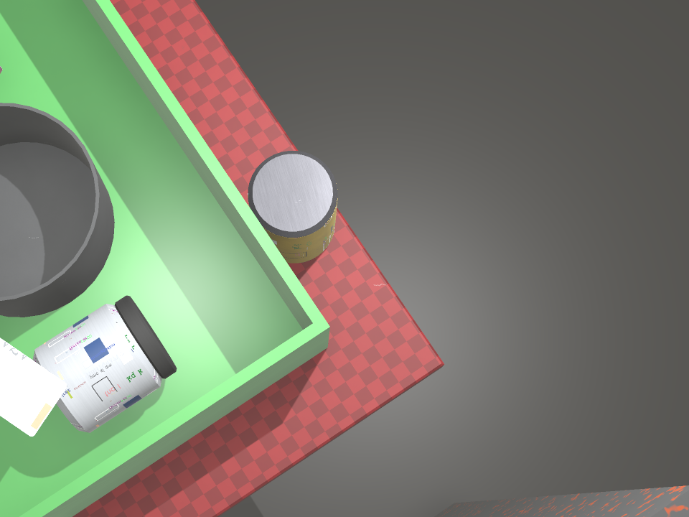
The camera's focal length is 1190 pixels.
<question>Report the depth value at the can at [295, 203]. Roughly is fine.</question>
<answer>38 inches.</answer>
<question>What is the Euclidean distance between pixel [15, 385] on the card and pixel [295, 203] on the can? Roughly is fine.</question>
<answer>11 inches.</answer>
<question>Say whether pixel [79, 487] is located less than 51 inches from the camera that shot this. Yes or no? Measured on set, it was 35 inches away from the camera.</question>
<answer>Yes.</answer>
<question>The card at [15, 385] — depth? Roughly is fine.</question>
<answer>37 inches.</answer>
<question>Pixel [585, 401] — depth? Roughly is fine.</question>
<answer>67 inches.</answer>
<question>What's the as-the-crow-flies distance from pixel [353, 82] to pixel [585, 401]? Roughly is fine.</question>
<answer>23 inches.</answer>
